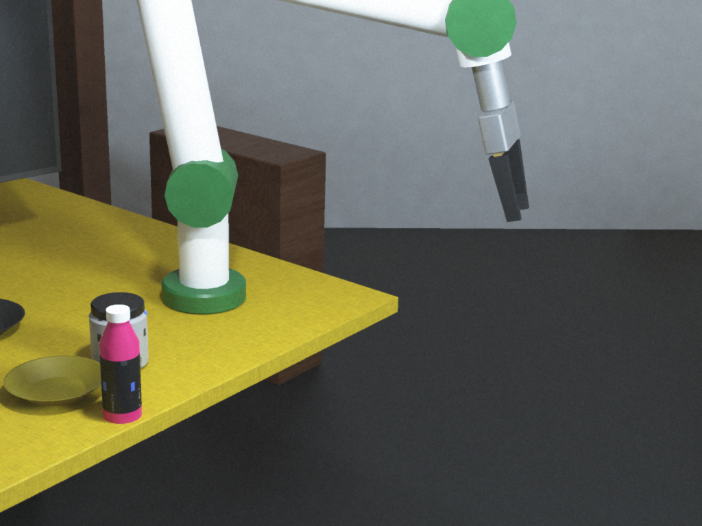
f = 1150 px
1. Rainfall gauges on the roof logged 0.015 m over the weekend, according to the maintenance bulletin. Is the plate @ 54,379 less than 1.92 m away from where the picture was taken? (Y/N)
Y
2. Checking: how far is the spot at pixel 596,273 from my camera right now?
4.27 m or so.
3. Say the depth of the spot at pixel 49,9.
Maybe 1.97 m.
